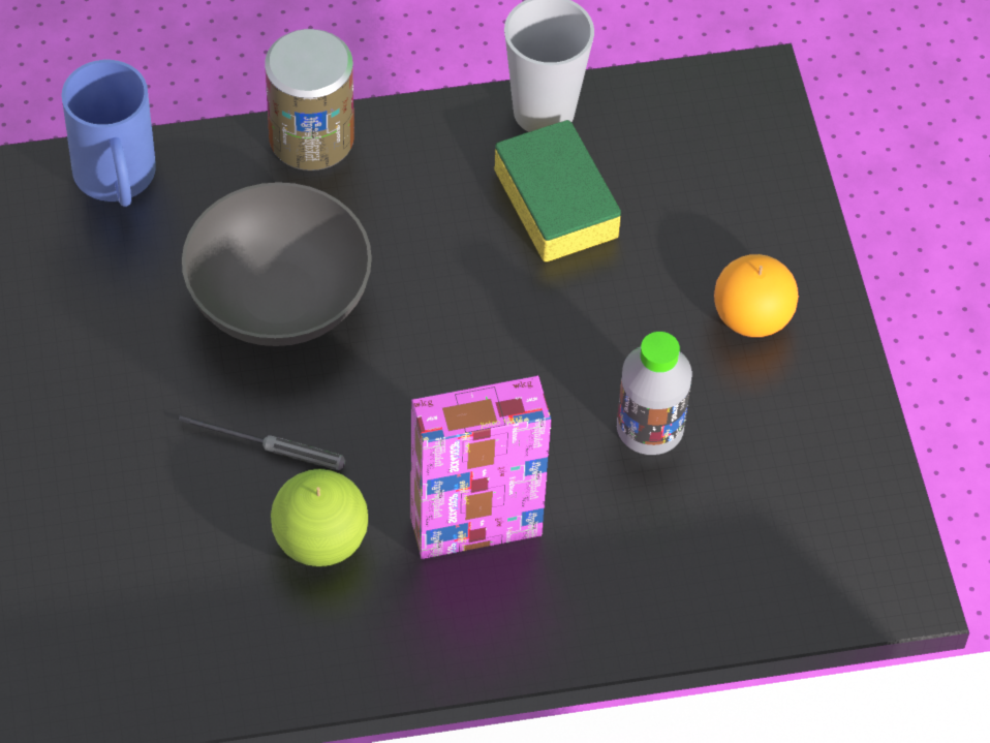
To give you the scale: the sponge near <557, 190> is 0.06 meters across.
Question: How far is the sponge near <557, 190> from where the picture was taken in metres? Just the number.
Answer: 2.03

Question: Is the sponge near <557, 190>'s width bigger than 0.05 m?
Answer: Yes

